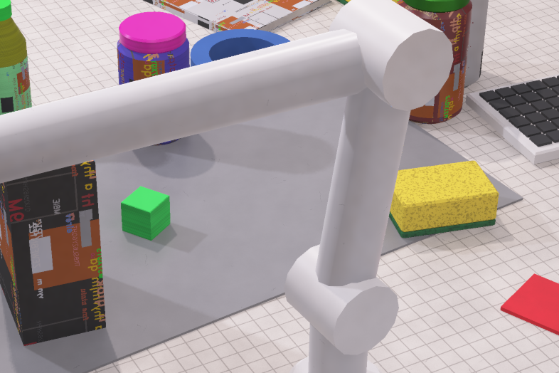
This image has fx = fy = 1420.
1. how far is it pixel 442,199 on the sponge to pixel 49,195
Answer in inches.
15 in
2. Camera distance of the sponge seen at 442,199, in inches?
50 in
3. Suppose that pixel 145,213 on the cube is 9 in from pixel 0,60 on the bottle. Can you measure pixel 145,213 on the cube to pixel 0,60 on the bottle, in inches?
9 in
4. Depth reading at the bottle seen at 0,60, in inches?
53 in
